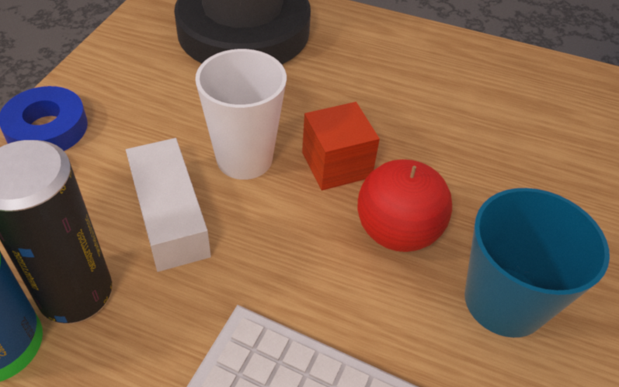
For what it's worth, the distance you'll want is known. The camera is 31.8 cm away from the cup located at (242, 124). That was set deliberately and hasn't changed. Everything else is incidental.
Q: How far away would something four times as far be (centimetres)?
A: 127.2 centimeters.
